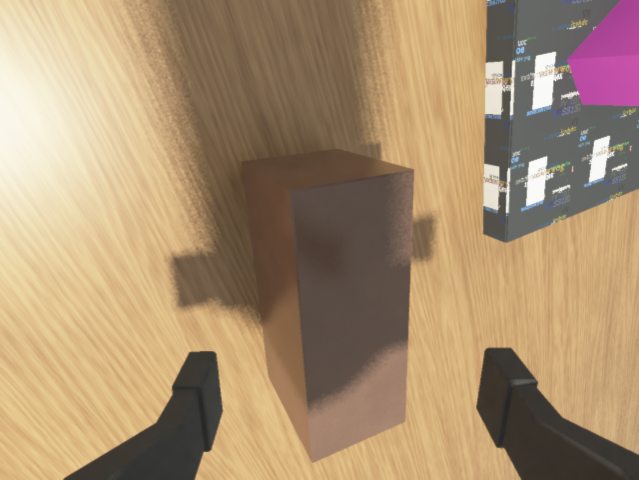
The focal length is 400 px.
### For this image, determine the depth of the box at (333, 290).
16.7cm

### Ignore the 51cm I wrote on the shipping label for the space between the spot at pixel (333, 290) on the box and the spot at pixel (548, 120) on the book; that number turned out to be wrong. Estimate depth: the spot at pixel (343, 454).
31.1cm

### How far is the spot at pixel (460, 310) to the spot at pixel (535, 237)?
8.7cm

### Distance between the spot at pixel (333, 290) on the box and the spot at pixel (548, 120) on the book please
19.6cm

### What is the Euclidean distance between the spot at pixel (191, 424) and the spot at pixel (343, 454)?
23.7cm

